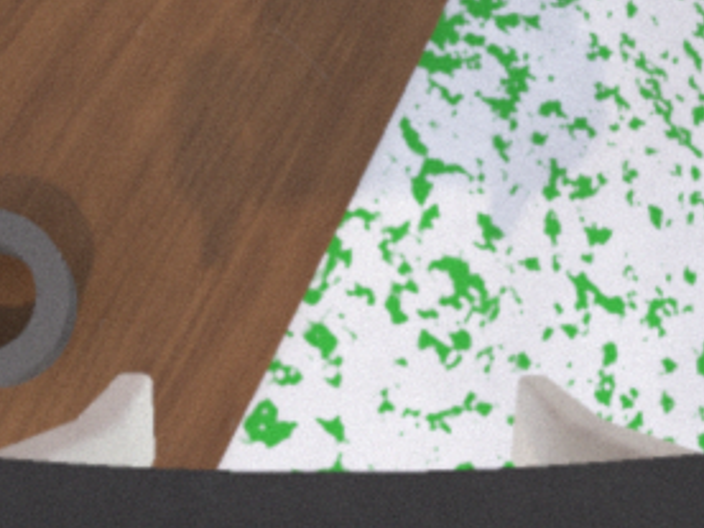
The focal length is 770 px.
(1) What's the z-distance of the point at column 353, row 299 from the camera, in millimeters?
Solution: 243
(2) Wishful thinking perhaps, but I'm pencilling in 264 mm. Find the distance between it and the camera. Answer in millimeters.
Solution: 243
